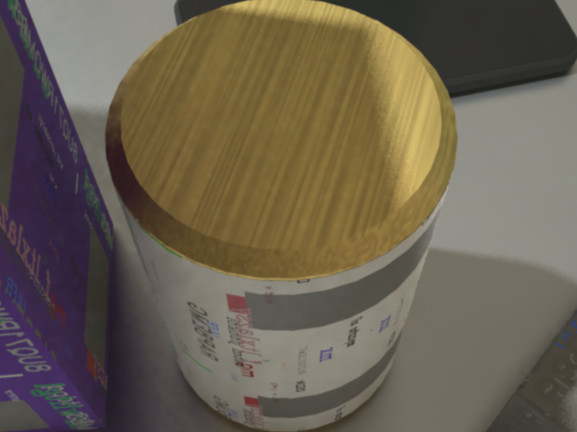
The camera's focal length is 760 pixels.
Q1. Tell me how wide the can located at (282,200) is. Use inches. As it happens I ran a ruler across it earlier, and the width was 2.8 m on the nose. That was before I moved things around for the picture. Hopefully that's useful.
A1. It looks closer to 2.8 in, so I'd double-check that 2.8 m.

